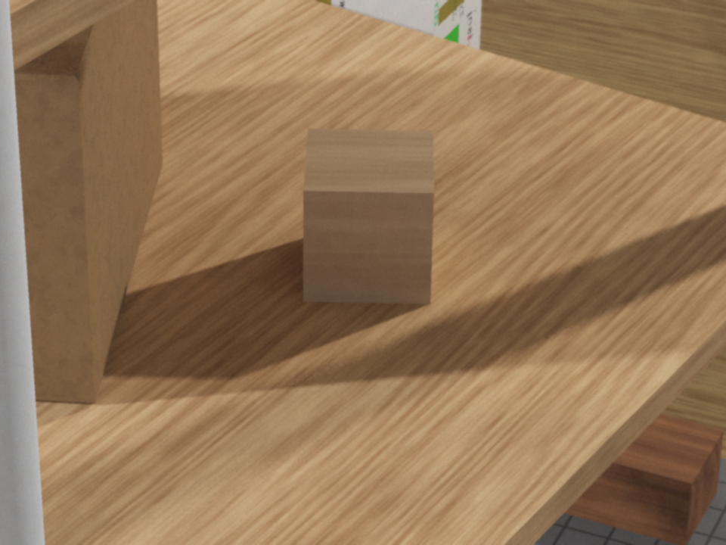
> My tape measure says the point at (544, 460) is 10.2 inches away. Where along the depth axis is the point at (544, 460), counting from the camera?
It's 10.2 inches away.
